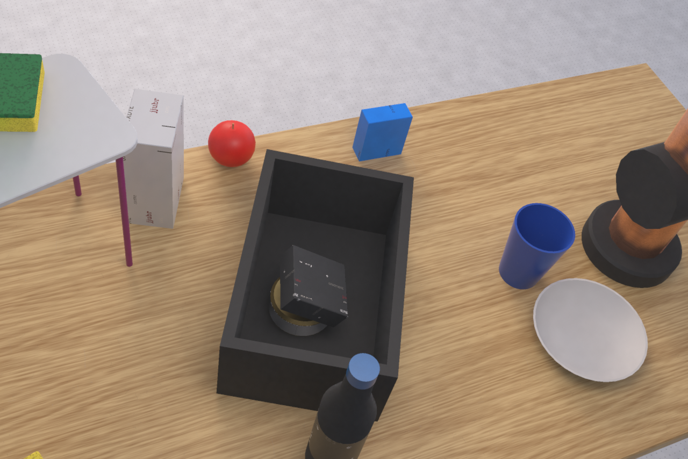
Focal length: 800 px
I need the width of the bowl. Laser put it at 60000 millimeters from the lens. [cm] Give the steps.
60000 millimeters can't be right, so I'll go by the picture.
Depth ≈ 108.6 cm
Opposite edges: (540, 293), (640, 366)
Size in the image = √((640 - 540)² + (366 - 293)²) = 124 px
Physical size = depth × size in the image / focal length = 108.6 × 124 / 800 = 16.8 cm
